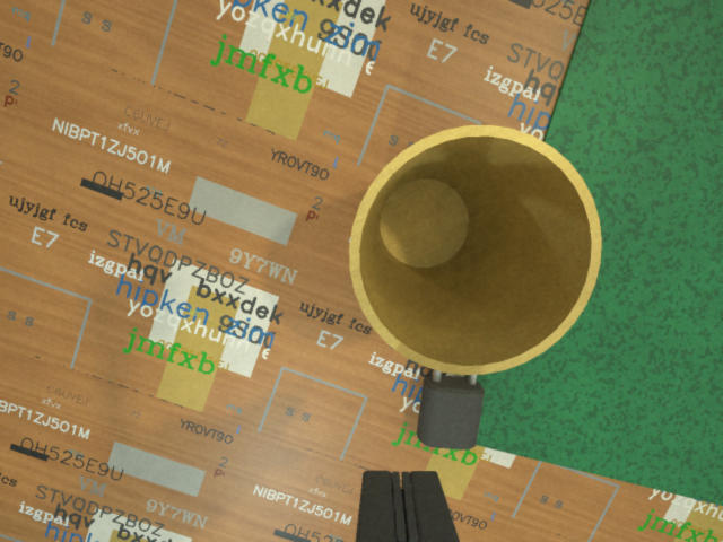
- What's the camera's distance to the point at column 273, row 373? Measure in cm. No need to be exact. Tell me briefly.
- The distance from the camera to the point at column 273, row 373 is 26 cm.
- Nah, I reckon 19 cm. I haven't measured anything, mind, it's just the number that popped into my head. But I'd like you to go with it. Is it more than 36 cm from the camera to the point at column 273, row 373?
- no
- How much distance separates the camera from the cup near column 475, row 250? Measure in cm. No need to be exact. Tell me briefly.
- The cup near column 475, row 250 sits 23 cm from the camera.
